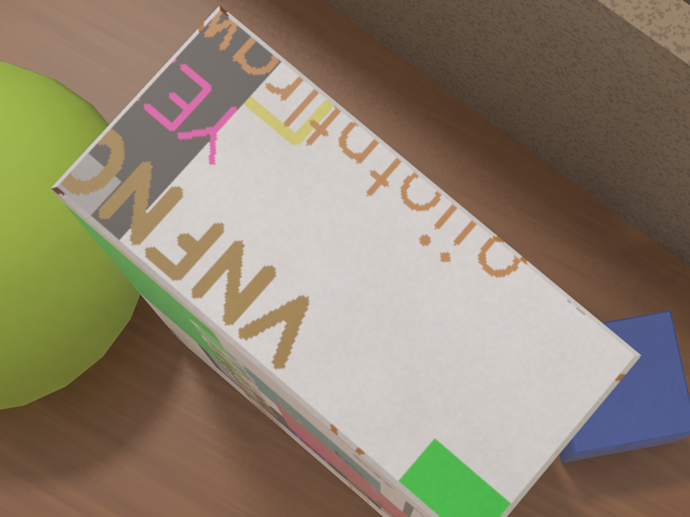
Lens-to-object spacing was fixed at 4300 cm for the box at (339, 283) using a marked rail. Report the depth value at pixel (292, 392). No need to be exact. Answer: 26 cm.
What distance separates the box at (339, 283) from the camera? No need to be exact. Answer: About 26 cm, going by the photo. Is 4300 cm a typo?
